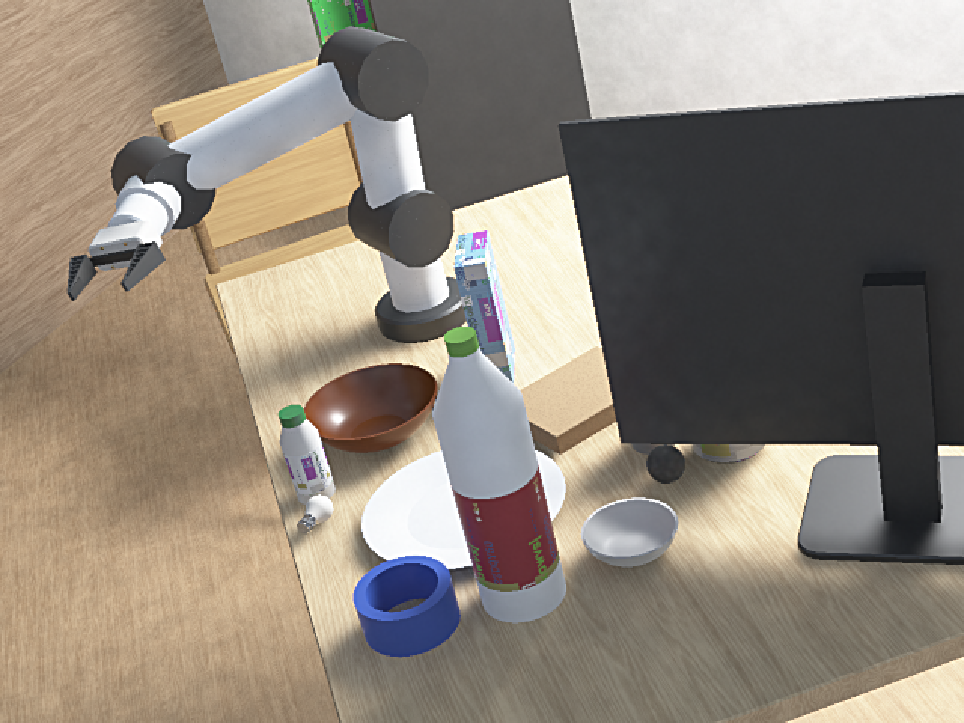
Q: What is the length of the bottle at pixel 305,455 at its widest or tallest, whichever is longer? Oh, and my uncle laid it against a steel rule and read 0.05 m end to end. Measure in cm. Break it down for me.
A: Physical size = 5.0 cm (given)
Answer: 5.0 cm
